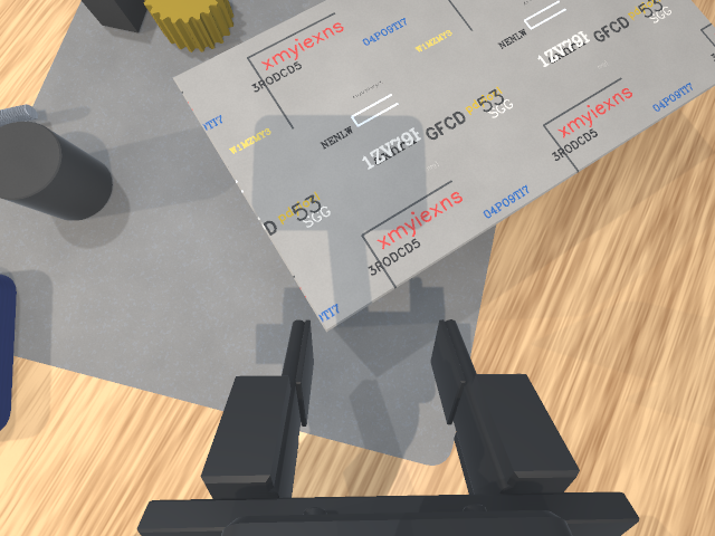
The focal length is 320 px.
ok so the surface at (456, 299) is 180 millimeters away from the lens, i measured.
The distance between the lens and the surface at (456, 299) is 180 millimeters.
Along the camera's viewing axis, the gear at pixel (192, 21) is 182 millimeters out.
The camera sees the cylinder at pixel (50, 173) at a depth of 149 millimeters.
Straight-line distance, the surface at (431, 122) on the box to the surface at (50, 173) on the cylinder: 177 millimeters.
